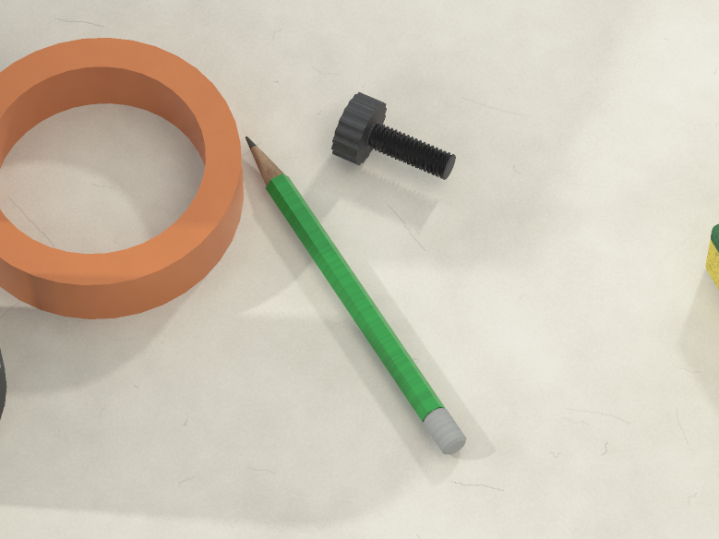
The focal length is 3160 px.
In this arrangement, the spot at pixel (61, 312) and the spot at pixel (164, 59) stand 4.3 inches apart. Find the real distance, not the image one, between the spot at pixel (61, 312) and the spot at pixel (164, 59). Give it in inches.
4.3 inches
